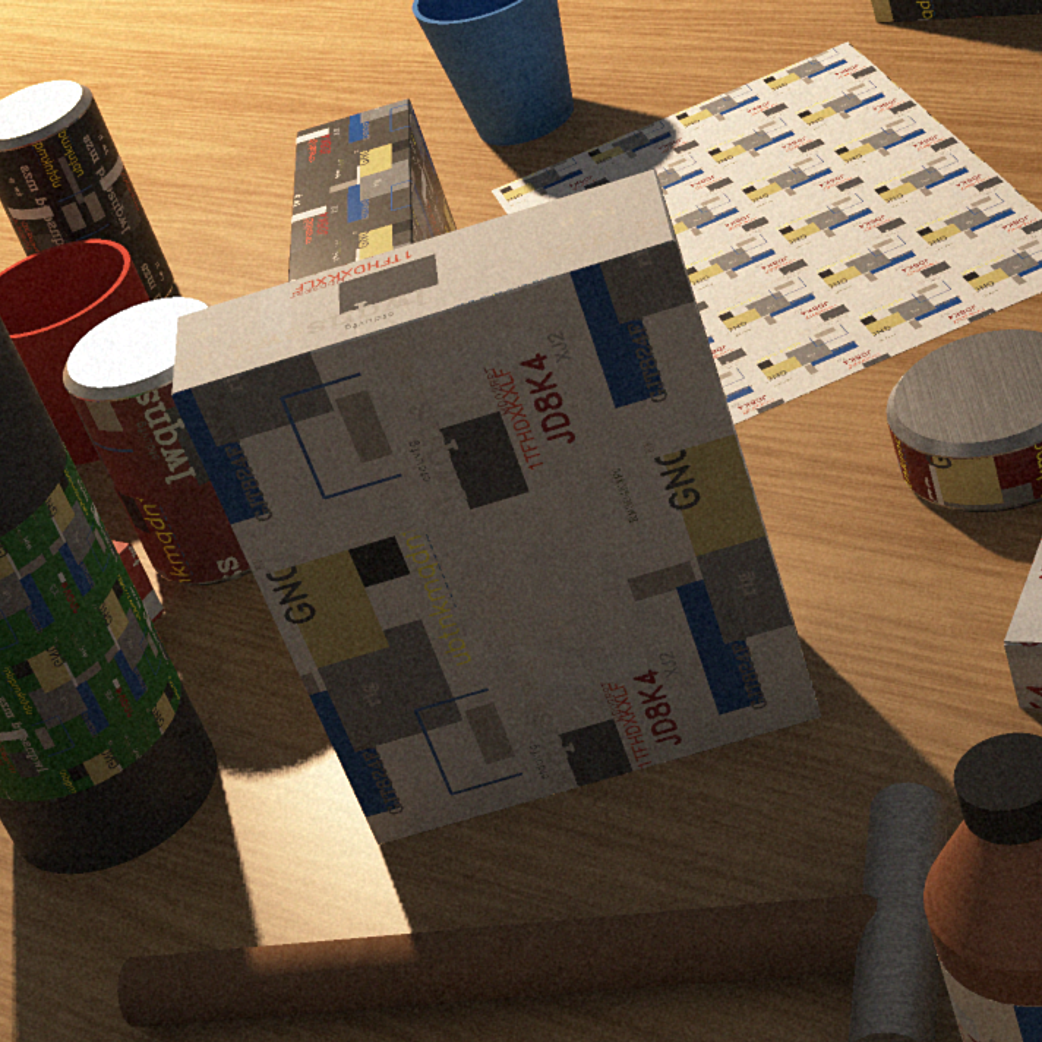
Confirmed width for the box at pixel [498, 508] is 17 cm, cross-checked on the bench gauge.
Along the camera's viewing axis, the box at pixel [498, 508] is 85.6 cm out.
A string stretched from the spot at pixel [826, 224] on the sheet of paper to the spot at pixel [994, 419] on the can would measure 24.7 cm.
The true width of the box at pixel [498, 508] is 17 cm.
